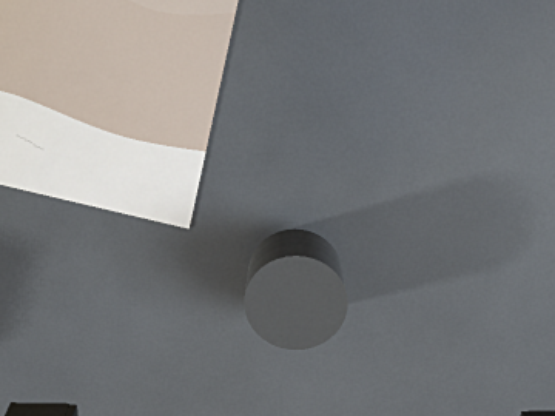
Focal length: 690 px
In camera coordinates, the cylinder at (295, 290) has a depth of 194 millimeters.
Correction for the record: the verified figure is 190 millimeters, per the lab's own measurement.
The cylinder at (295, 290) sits 190 millimeters from the camera.
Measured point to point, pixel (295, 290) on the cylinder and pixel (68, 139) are 79 millimeters apart.
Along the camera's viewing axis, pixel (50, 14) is 189 millimeters out.
